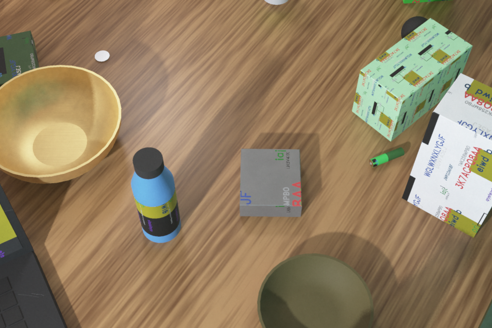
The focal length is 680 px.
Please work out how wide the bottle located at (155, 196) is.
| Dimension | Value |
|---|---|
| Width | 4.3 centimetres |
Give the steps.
True size = 4.3 cm (from the question)
No estimate is needed, so the answer is 4.3 cm.
